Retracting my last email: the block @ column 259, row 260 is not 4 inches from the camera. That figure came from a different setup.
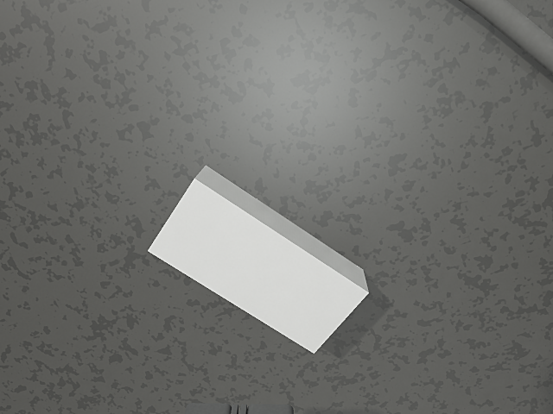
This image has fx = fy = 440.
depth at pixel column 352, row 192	5 inches
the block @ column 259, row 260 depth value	5 inches
